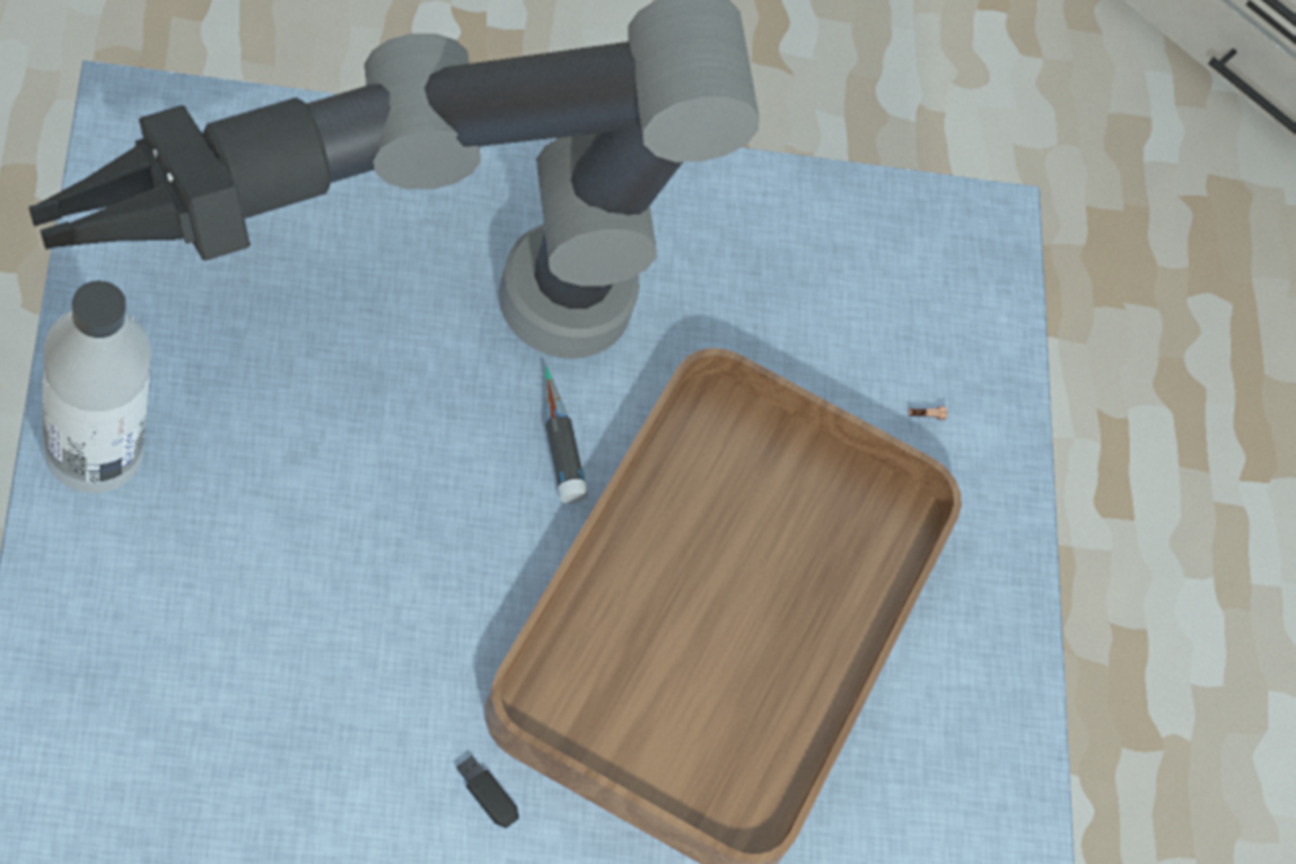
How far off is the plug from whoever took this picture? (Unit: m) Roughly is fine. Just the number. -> 1.6
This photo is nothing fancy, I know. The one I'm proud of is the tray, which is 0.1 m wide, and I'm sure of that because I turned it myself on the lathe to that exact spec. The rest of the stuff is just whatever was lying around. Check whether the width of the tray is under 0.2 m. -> Yes
